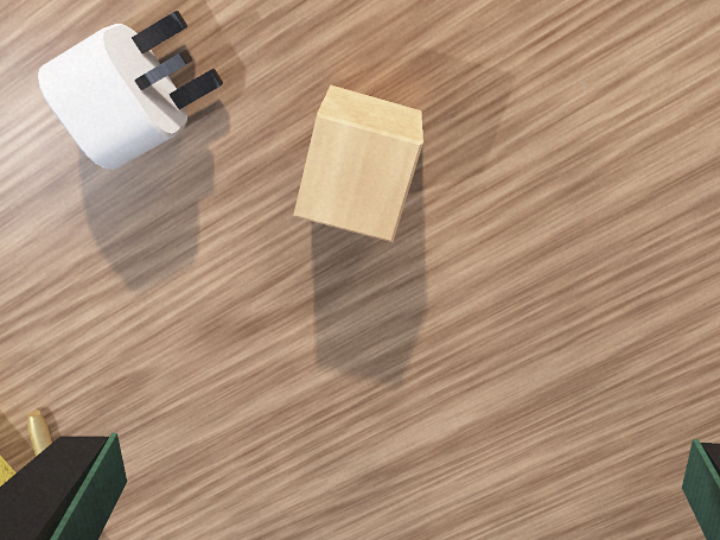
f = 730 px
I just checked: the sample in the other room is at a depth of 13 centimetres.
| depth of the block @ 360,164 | 23.6 centimetres. |
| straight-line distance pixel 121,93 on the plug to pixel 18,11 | 6.4 centimetres. |
